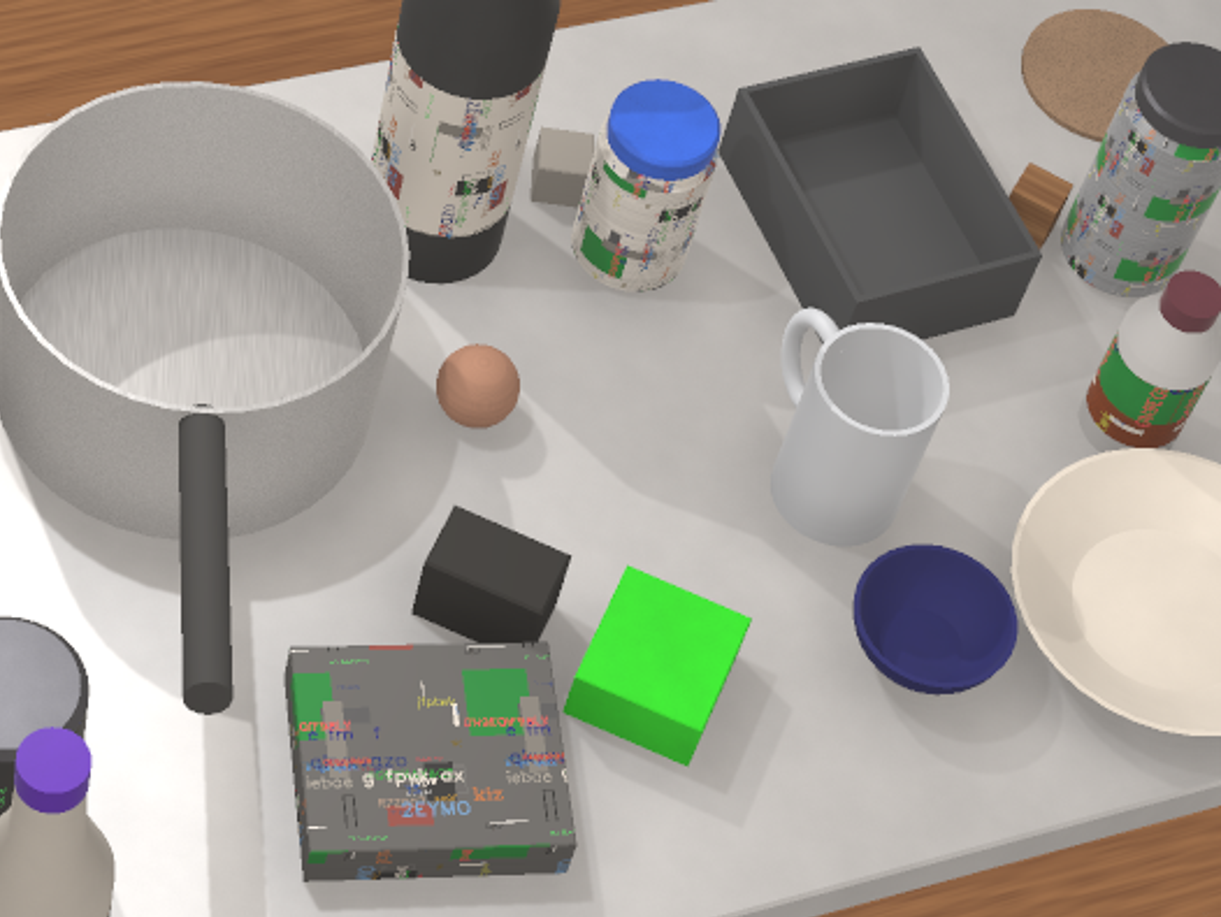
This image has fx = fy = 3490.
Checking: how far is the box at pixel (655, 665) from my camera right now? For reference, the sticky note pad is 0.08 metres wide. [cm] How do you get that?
Real size ≈ 6.5 cm
Opposite edges: (594, 637), (717, 692)
Apparent size = √((717 - 594)² + (692 - 637)²) = 135 px
Depth = focal length · real size / apparent size = 3490 · 6.5 / 135 = 168.0 cm
